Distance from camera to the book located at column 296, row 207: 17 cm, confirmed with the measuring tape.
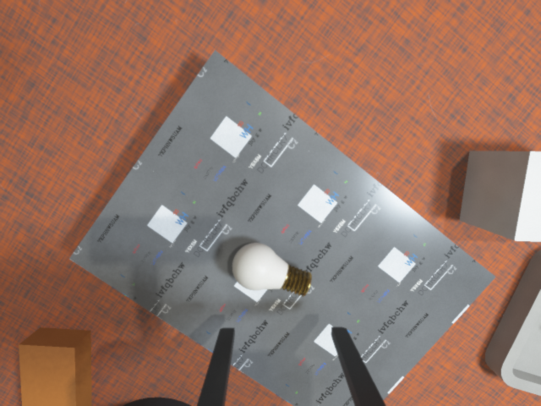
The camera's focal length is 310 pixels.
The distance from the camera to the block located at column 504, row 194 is 16 cm.
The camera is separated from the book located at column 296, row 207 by 17 cm.
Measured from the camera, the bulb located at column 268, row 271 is 15 cm away.
